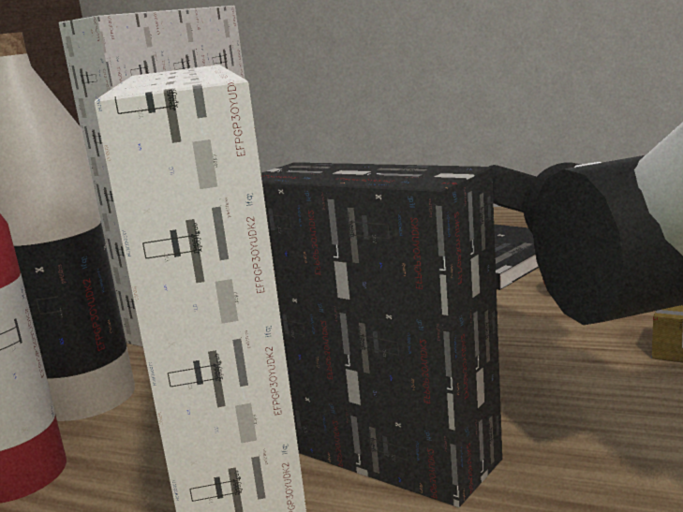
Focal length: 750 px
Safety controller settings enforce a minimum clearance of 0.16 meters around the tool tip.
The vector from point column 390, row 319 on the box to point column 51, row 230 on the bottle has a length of 0.289 meters.
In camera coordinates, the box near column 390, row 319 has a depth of 0.447 meters.
